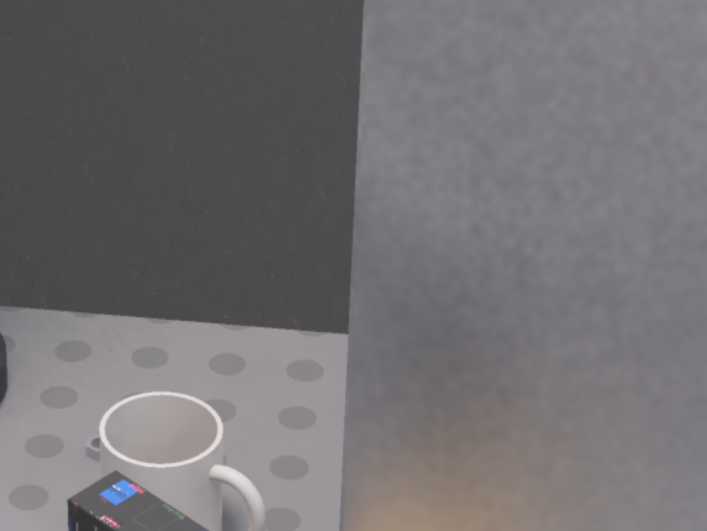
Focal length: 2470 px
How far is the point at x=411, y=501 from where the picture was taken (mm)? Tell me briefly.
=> Somewhere near 1403 millimeters.
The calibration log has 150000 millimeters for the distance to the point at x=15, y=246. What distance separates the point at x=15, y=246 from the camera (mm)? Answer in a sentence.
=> It looks closer to 3217 millimeters, so I'd double-check that 150000 millimeters.
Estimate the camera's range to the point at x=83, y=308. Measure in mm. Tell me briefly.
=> 3106 millimeters from the camera.
